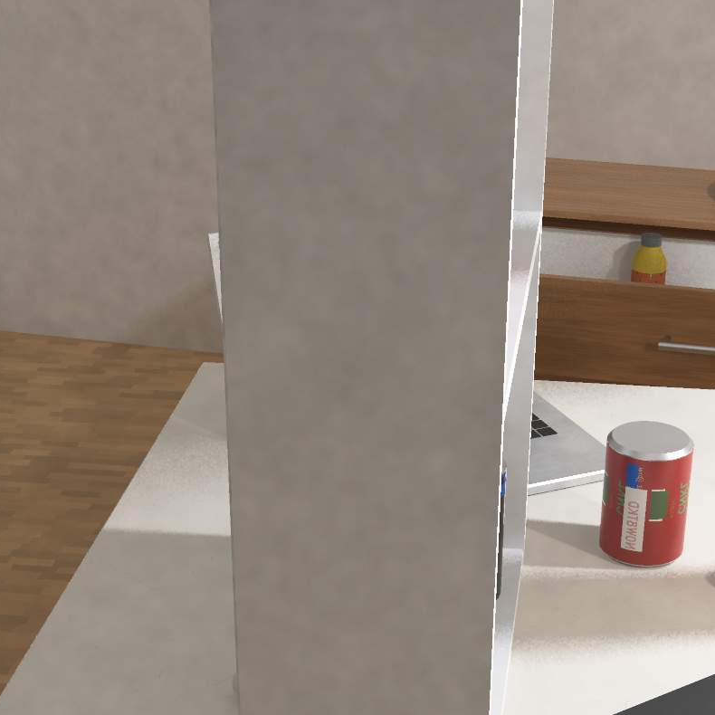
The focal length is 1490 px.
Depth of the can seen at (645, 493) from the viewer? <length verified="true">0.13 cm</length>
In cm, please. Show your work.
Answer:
0.13 cm can't be right, so I'll go by the picture.
Real span ≈ 12.7 cm
Edge pixels: (637, 566), (652, 420)
Span in the image = √((652 − 637)² + (566 − 420)²) = 147 px
Distance = focal length × real span ÷ span in the image = 1490 × 12.7 ÷ 147 = 128.7 cm
